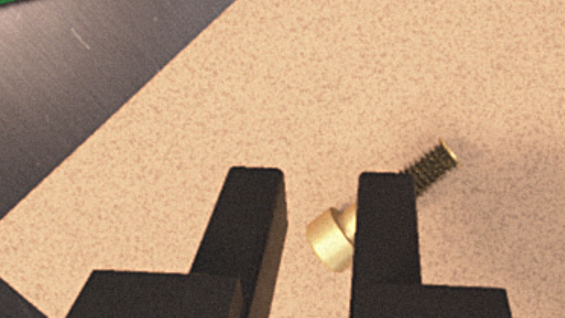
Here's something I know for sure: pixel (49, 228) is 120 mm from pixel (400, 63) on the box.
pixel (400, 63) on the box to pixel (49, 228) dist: 120 mm.
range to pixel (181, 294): 76 mm.
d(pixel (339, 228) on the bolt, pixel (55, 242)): 90 mm.
